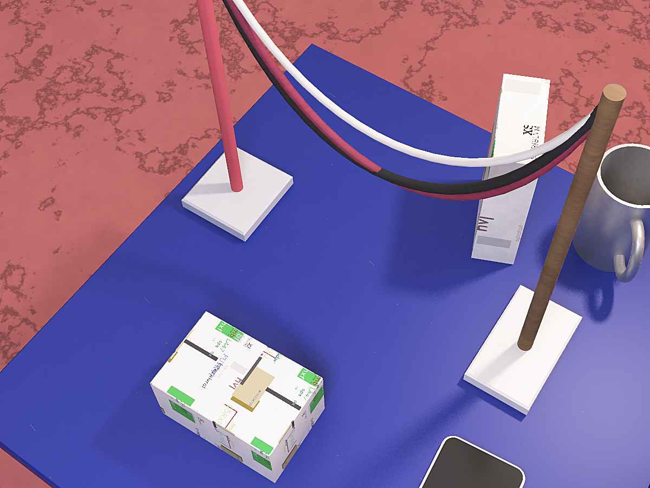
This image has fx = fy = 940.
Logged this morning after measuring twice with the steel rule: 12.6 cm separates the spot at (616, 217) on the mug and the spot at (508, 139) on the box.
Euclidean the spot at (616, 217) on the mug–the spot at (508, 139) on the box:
12.6 cm.
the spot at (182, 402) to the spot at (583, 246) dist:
39.7 cm.
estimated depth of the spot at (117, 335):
85.6 cm.
